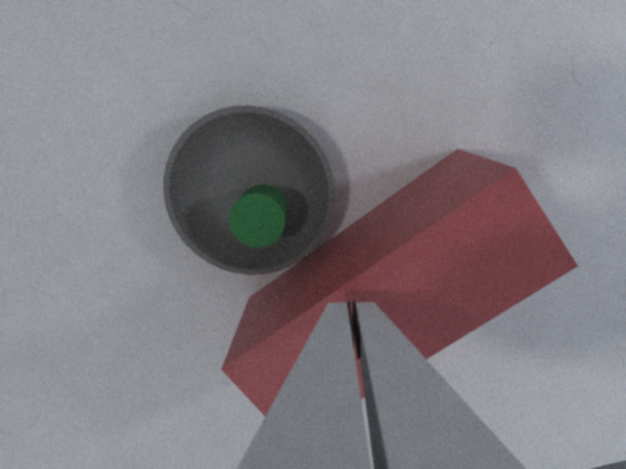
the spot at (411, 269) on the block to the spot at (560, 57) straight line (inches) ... 5.2
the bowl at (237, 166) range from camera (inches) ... 8.6
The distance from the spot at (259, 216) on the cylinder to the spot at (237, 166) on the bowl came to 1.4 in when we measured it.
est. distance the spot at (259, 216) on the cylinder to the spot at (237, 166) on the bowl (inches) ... 1.4
